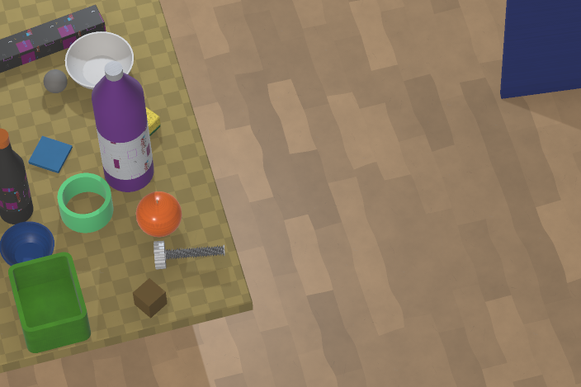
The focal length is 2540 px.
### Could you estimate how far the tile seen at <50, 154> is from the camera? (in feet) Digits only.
14.7

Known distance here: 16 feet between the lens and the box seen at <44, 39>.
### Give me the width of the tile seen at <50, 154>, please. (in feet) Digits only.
0.2

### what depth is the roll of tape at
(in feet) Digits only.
15.5

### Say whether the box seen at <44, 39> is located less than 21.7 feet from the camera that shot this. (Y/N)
Y

